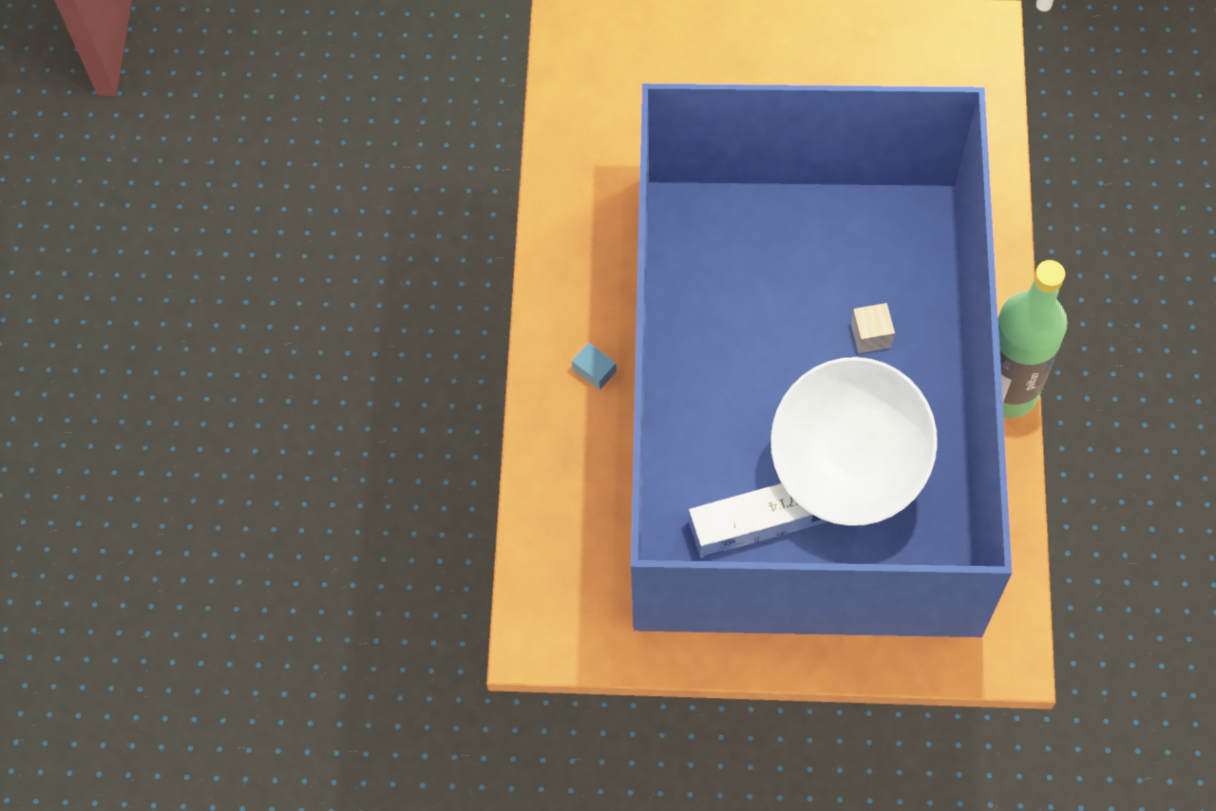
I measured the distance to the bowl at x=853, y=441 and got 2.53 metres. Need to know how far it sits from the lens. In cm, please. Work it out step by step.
Distance = 253.0 cm, as given
So the depth is 253.0 cm.
